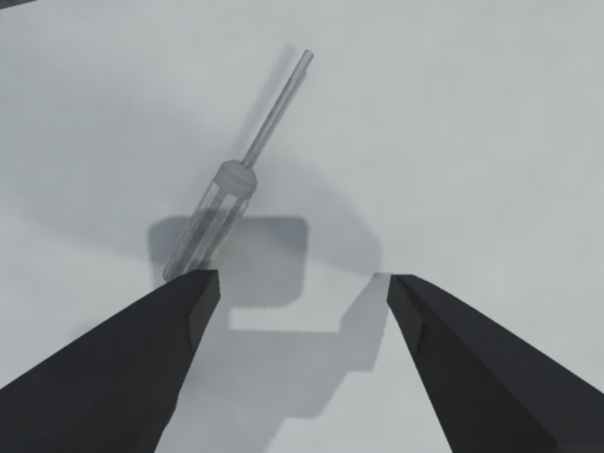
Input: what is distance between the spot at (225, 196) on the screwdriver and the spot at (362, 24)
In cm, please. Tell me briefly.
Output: Straight line: 7.6 centimeters.
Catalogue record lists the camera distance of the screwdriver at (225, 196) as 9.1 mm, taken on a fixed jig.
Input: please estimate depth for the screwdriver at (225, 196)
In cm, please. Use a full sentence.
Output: It looks closer to 9.1 centimeters, so I'd double-check that 9.1 mm.
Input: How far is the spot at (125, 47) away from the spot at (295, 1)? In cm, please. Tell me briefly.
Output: Just about 6.2 centimeters.
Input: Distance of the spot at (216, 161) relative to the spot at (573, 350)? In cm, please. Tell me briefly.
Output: Close to 20.1 centimeters.
